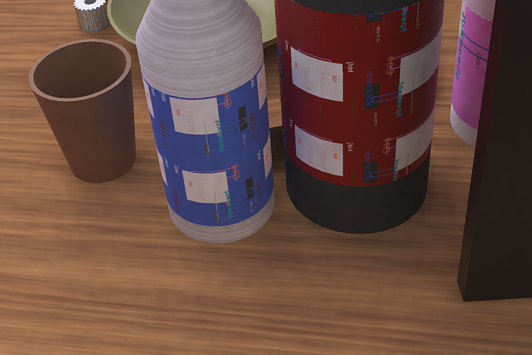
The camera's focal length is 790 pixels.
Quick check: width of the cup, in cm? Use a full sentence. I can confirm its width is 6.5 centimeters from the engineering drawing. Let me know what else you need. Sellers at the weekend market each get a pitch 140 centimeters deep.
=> The cup has a width of 6.5 centimeters.
